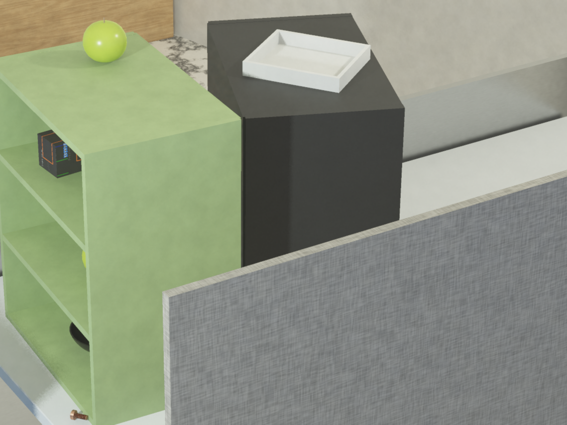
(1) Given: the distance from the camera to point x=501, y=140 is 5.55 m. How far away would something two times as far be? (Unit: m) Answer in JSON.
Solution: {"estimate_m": 11.1}
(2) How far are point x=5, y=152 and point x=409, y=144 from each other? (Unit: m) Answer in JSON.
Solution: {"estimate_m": 1.47}
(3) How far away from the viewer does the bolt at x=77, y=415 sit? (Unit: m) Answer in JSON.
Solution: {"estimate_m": 4.21}
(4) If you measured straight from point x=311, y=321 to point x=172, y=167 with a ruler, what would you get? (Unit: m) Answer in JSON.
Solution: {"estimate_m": 0.53}
